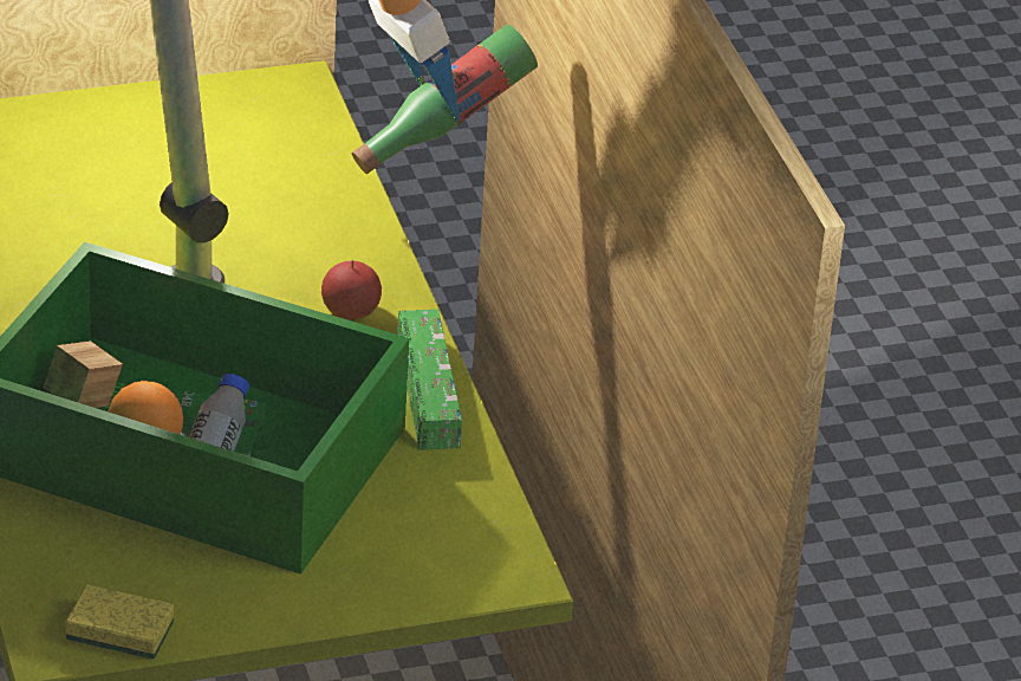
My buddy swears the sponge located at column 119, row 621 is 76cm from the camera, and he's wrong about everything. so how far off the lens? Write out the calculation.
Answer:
True size ≈ 9.6 cm
Endpoints: (72, 610), (166, 632)
Apparent size = √((166 - 72)² + (632 - 610)²) = 97 px
Focal length ≈ 3700 px
Depth = focal length · true size / apparent size = 3700 · 9.6 / 97 = 366.2 cm
